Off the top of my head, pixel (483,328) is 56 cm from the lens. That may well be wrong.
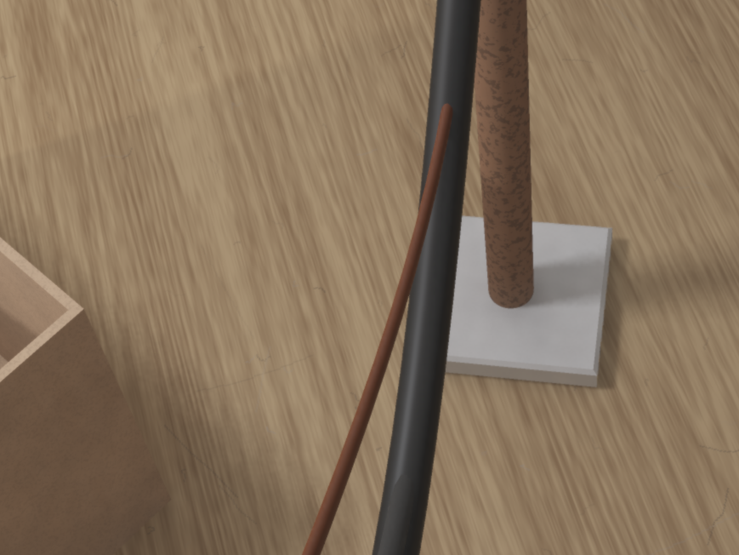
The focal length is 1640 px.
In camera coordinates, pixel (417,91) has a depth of 88.5 cm.
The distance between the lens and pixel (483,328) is 78.3 cm.
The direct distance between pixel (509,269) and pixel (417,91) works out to 16.4 cm.
